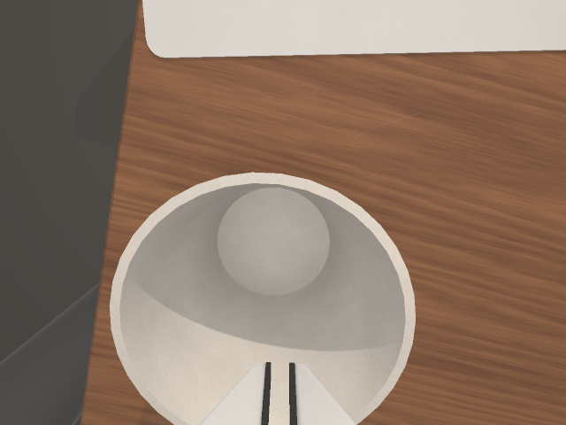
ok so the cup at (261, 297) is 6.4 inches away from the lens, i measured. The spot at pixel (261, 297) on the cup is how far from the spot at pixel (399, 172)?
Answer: Around 3.2 inches
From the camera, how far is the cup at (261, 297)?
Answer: 6.4 inches
